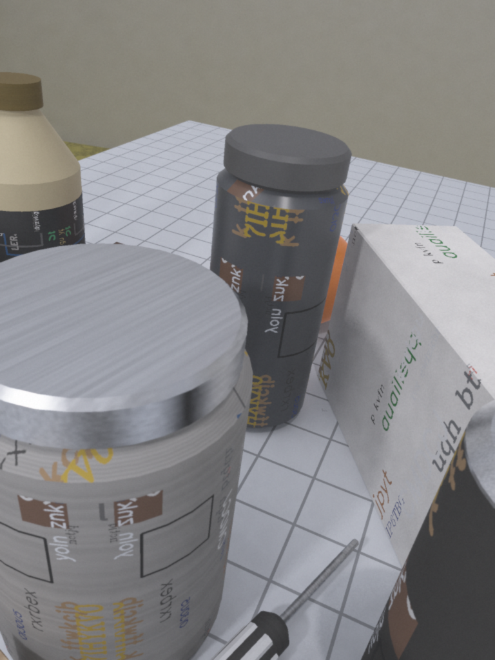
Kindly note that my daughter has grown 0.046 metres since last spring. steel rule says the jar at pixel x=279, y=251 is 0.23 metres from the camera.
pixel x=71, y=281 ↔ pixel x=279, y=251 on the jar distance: 0.104 metres.
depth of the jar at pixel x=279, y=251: 0.23 metres.
